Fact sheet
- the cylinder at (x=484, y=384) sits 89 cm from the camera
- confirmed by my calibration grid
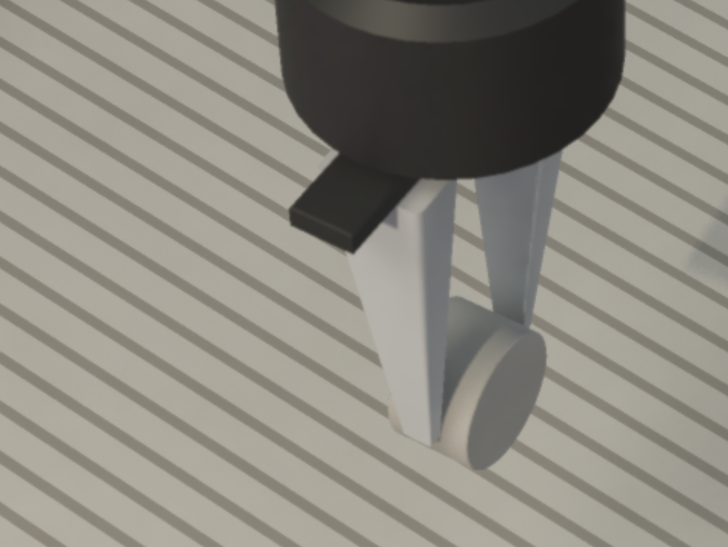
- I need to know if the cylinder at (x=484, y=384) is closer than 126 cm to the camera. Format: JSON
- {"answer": true}
